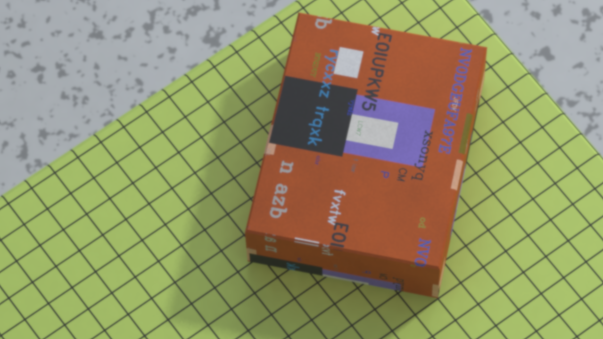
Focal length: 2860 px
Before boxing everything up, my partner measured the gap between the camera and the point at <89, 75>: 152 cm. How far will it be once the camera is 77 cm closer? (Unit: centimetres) 75 cm.
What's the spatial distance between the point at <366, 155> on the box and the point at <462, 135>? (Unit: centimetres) About 2.8 cm.
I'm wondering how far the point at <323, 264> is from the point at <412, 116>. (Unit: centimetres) About 5.1 cm.
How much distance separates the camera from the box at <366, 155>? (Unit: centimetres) About 82.9 cm.
